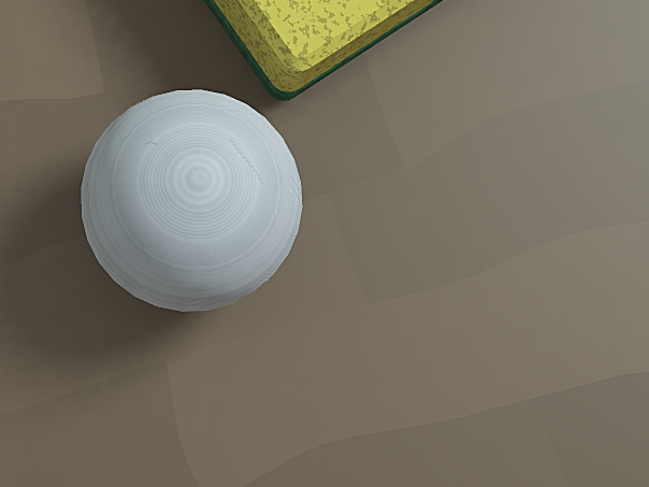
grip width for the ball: 3.8 cm
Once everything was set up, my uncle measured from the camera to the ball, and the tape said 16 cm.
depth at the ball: 16 cm
